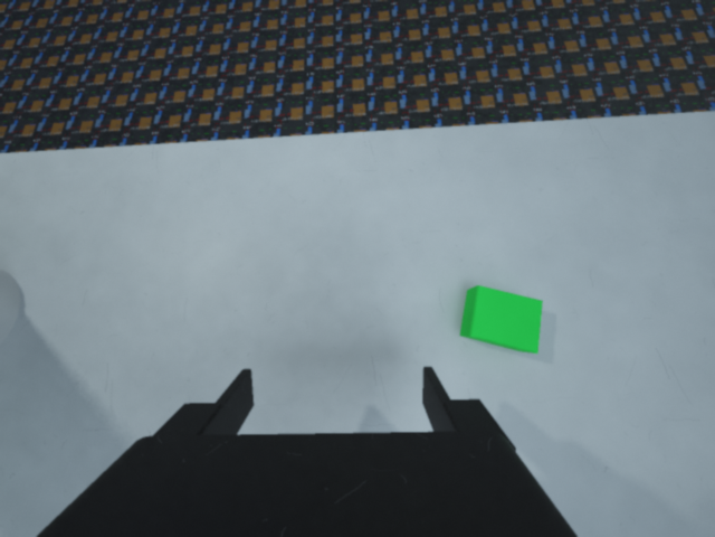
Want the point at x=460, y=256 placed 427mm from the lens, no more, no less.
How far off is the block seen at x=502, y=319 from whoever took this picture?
Roughly 184mm
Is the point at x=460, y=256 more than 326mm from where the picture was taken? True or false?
False
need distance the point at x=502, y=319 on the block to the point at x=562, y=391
Roughly 75mm
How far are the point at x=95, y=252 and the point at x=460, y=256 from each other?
Roughly 335mm
